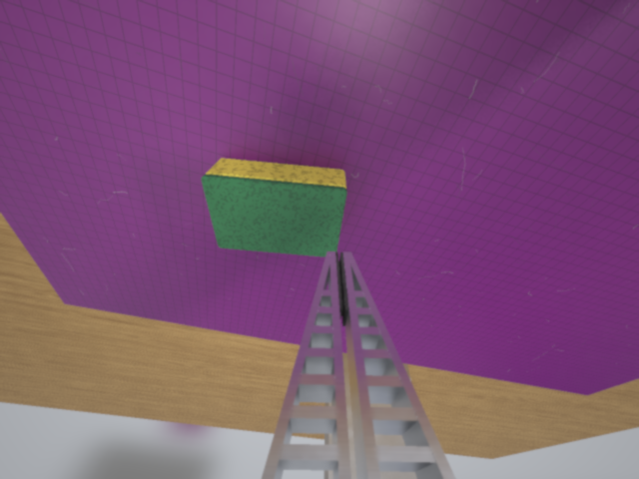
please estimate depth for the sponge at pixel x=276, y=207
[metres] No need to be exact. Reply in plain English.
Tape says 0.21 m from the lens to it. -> The range from the camera to the sponge at pixel x=276, y=207 is 0.21 m.
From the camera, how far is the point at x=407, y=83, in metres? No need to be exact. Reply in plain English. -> In camera coordinates, the point at x=407, y=83 has a depth of 0.19 m.
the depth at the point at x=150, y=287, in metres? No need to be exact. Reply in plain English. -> Measured from the camera, the point at x=150, y=287 is 0.36 m away.
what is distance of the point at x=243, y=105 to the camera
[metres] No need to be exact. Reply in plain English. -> The distance from the camera to the point at x=243, y=105 is 0.2 m.
